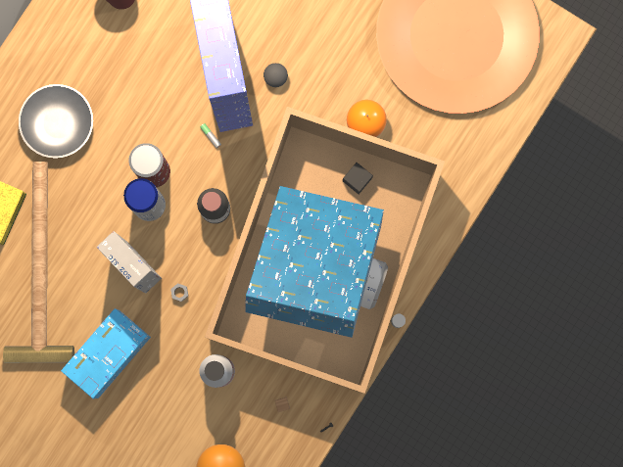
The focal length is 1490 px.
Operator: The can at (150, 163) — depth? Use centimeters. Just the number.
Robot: 230
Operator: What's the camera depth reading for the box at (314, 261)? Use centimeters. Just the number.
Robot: 227
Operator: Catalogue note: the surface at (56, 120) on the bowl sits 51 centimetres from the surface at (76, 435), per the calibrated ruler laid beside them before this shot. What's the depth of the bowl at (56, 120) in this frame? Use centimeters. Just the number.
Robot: 243
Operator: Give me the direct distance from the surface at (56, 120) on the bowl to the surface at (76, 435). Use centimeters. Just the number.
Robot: 51
